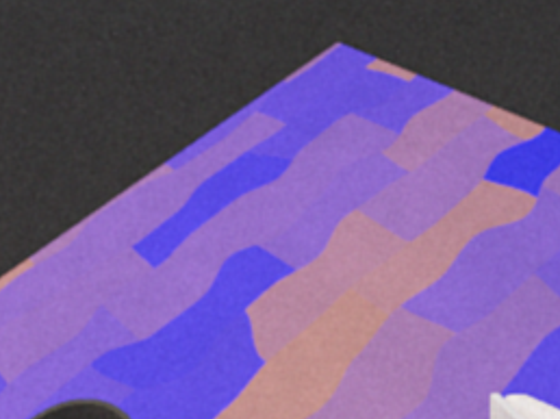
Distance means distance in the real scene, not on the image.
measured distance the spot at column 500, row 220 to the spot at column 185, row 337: 22.6 centimeters
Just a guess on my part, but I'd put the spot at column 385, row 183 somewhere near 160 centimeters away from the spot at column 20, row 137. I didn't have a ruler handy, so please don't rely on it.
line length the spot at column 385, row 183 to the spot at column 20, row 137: 162.2 centimeters
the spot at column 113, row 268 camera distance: 55.7 centimeters
